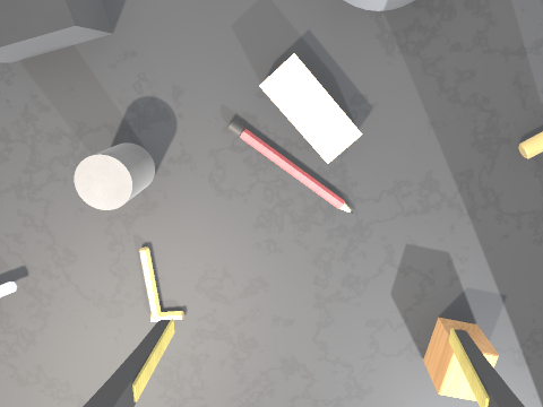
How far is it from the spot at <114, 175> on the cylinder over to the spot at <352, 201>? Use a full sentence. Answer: Measured in 3D, the distance from the spot at <114, 175> on the cylinder to the spot at <352, 201> is 0.156 metres.
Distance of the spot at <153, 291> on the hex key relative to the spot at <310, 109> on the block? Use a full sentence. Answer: The Euclidean distance from the spot at <310, 109> on the block to the spot at <153, 291> on the hex key measures 0.175 metres.
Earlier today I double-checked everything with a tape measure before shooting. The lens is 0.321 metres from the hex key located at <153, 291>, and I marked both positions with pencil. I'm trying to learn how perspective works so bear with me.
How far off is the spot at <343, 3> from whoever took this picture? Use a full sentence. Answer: The distance between the lens and the spot at <343, 3> is 0.266 metres.
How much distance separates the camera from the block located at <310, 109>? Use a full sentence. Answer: The camera is separated from the block located at <310, 109> by 0.265 metres.
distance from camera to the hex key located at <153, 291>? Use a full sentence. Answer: The z-distance from the camera to the hex key located at <153, 291> is 0.321 metres.
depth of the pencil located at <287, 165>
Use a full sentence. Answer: Seen from the camera, the pencil located at <287, 165> lies at a depth of 0.29 metres.
